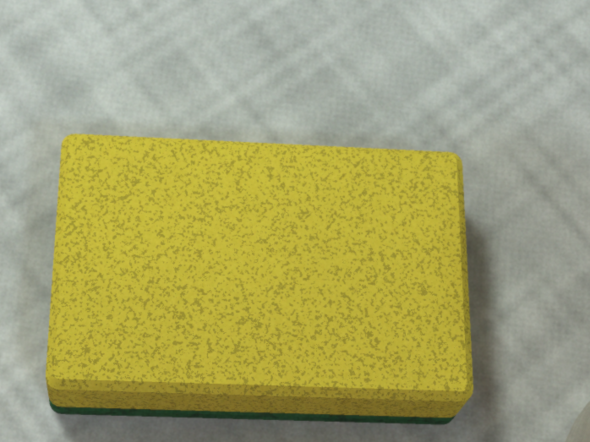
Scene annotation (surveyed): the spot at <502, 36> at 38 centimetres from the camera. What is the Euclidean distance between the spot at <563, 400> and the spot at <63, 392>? Straight line: 11.6 centimetres.
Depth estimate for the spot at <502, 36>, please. That's given as 38 centimetres.
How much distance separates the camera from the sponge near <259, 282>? 32.3 centimetres.
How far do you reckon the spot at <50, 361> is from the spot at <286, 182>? I get 6.6 centimetres.
